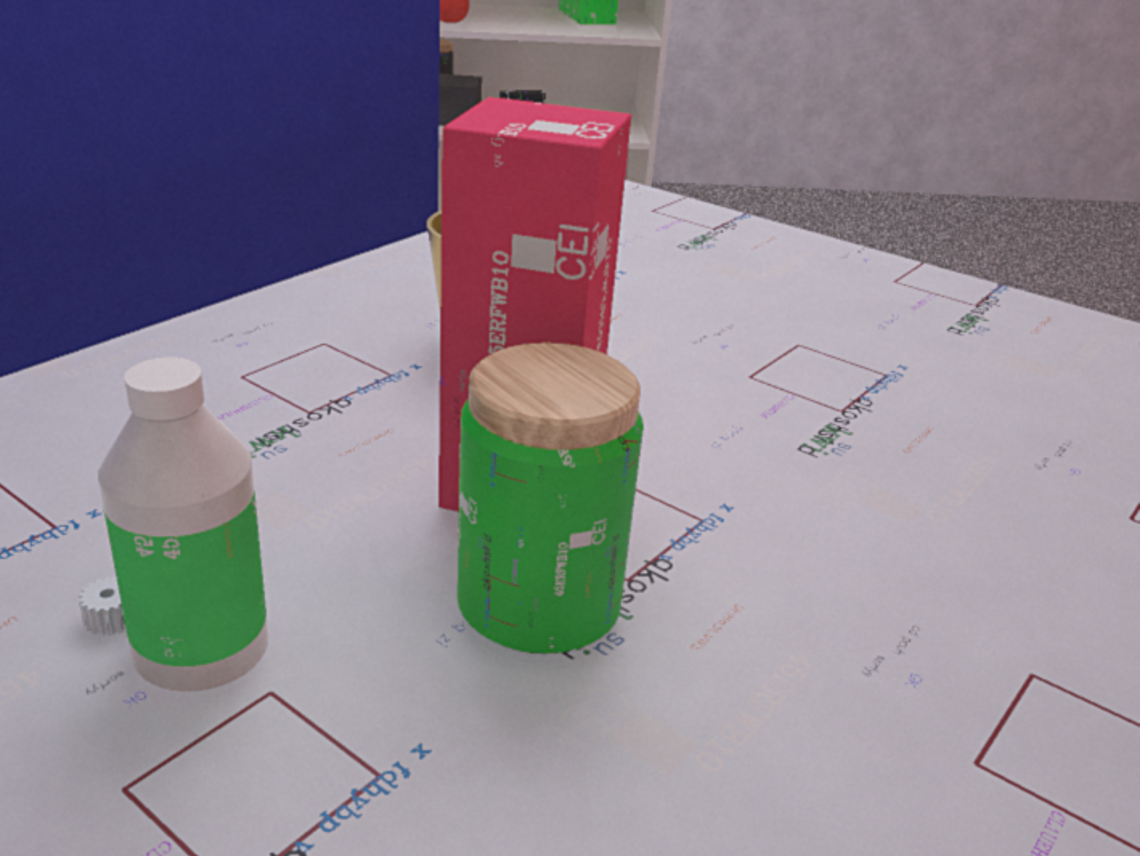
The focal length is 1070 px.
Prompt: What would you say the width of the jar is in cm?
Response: 7.8

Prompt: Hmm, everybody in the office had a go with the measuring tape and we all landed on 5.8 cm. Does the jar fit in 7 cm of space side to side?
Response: Yes.

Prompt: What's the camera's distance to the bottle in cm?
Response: 32.5

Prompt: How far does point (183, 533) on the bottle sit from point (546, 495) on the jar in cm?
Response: 11.3

